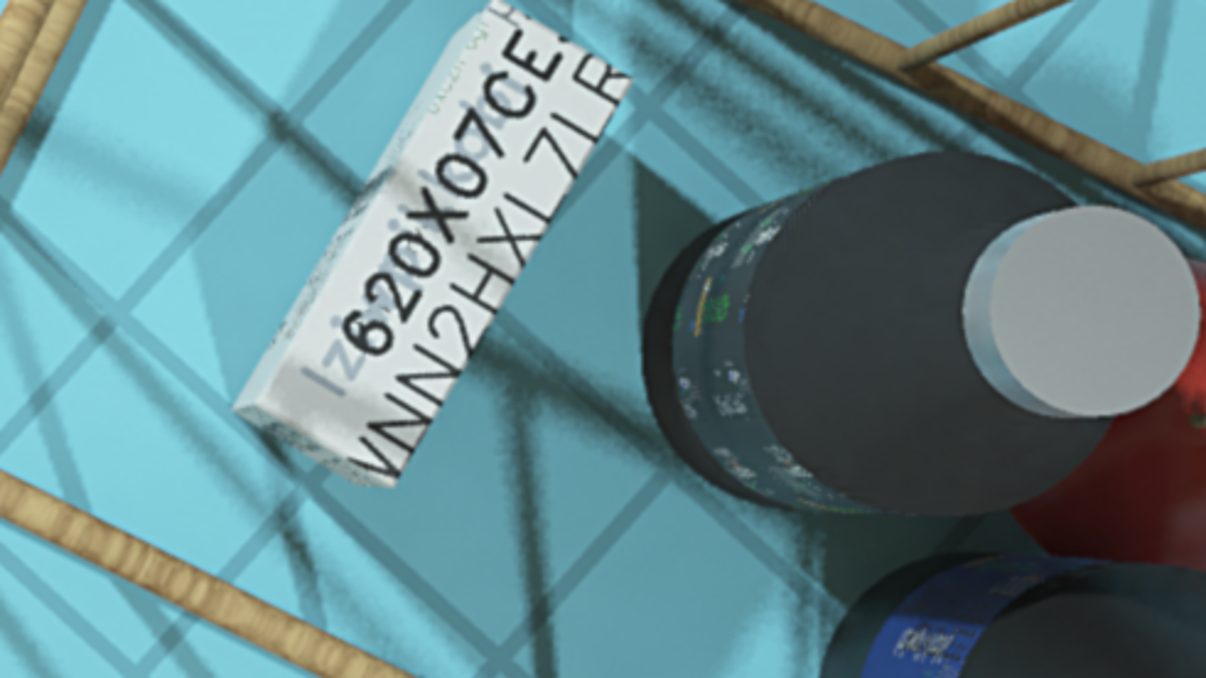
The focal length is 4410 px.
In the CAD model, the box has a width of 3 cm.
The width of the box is 3 cm.
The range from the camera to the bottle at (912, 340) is 65.4 cm.
